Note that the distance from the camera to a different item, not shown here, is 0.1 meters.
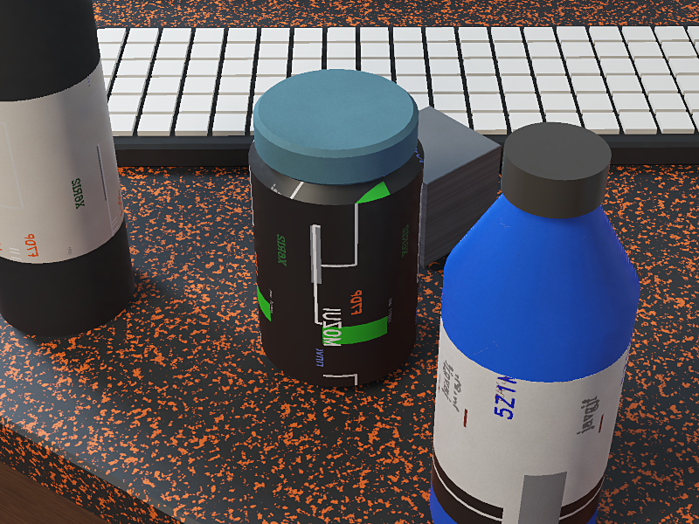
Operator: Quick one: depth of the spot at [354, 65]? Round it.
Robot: 0.65 meters
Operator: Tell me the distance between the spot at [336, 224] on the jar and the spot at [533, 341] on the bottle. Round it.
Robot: 0.1 meters
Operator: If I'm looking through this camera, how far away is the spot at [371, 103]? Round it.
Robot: 0.43 meters
